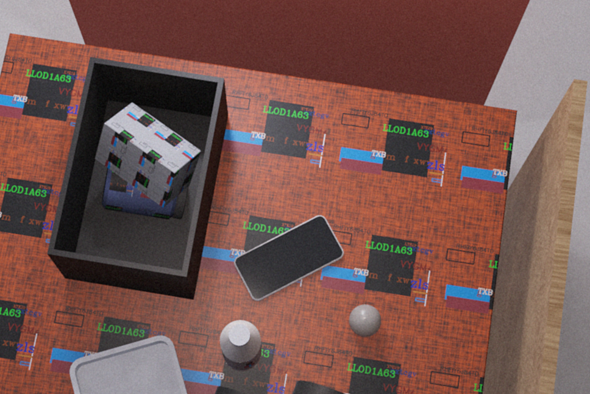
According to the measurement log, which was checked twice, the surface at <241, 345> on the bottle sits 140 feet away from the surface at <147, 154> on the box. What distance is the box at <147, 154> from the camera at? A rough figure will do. ~6 feet
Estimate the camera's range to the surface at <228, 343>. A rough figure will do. ~6 feet
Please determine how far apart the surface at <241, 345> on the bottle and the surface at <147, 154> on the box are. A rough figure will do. 140 feet can't be right. It looks like about 1 foot.
